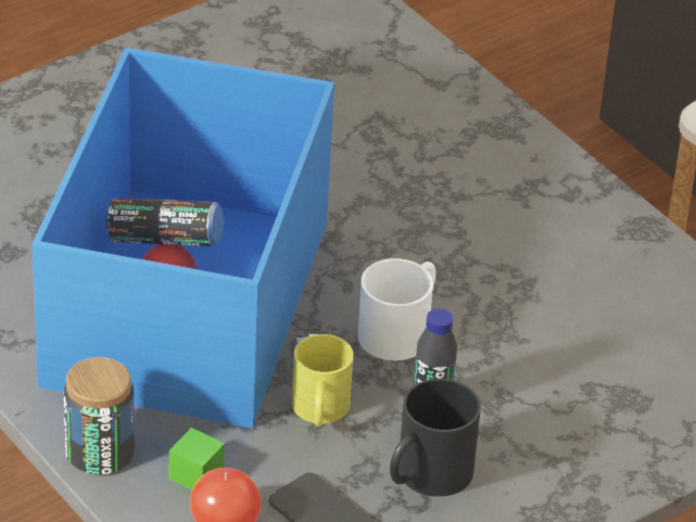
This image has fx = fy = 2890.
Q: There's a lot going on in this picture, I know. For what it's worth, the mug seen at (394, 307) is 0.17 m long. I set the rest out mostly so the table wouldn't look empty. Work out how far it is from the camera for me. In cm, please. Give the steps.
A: Real size ≈ 17.0 cm (given)
Edge pixels: (387, 359), (400, 259)
Size in the image = √((400 − 387)² + (359 − 259)²) = 101 px
Depth = focal length × real size / size in the image = 2890 × 17.0 / 101 = 486.4 cm
